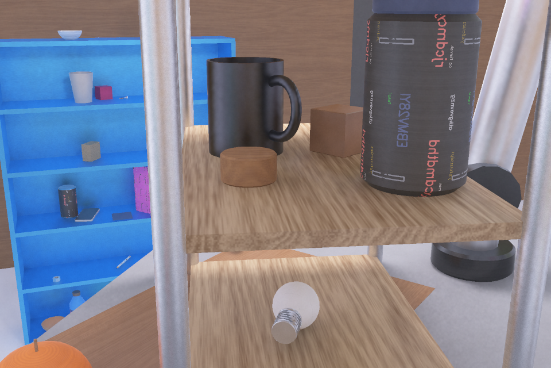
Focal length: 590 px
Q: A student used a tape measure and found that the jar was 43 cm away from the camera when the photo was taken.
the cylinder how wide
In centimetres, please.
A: 4.5 centimeters
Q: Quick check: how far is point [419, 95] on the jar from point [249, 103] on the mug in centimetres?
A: 17.7 centimeters
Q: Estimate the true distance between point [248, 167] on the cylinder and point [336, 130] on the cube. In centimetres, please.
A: 13.4 centimeters
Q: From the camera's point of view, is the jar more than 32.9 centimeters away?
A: yes
